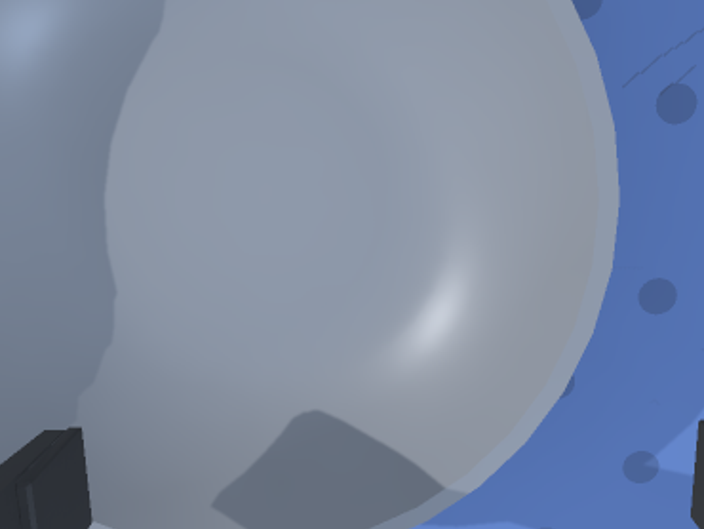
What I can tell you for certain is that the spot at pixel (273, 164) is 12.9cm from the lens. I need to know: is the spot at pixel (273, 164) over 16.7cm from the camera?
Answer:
no
